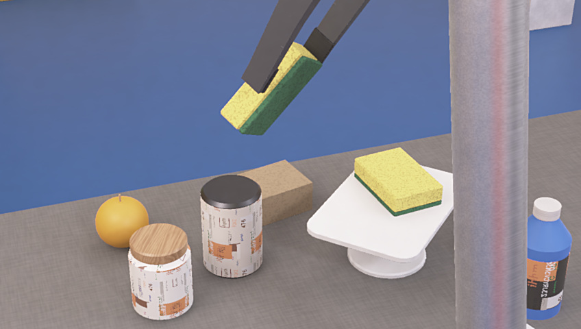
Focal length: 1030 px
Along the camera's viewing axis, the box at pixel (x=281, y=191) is 53.5 inches out.
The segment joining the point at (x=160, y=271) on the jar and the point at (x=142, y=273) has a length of 0.9 inches.
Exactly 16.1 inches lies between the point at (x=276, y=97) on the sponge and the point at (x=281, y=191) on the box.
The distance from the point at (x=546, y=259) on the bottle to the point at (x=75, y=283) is 22.2 inches.
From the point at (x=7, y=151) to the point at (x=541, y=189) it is 68.8 inches.
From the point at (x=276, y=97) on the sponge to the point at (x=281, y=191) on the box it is 16.1 inches.
